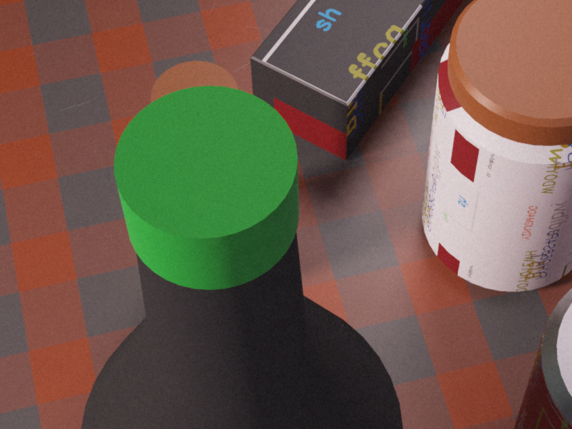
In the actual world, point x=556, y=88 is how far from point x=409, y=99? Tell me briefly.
Estimated: 15 cm.
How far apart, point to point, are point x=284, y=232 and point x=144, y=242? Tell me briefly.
About 2.3 cm apart.
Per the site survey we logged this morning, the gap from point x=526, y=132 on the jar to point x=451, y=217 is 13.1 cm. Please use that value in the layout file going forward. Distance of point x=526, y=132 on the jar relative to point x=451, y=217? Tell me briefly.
Straight line: 13.1 cm.
